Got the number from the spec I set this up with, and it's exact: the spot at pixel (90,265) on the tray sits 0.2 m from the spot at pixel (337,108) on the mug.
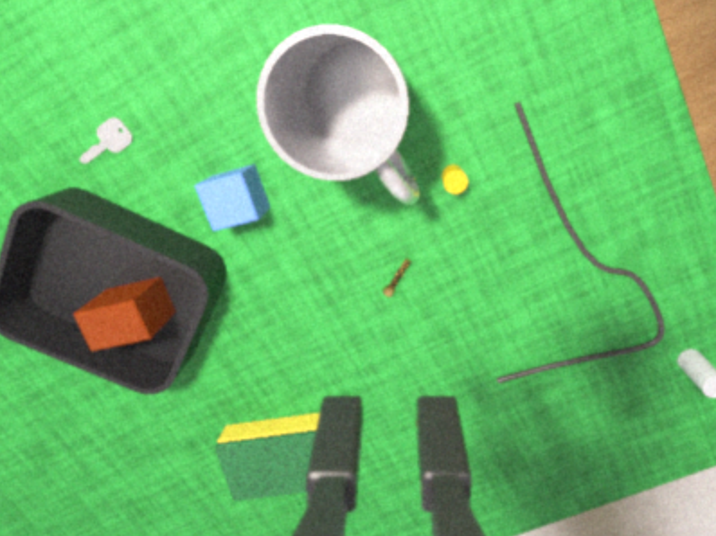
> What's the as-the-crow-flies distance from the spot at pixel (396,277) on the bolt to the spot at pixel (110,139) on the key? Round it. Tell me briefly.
I get 0.2 m.
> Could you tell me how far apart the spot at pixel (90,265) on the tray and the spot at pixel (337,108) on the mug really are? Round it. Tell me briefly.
Straight line: 0.2 m.
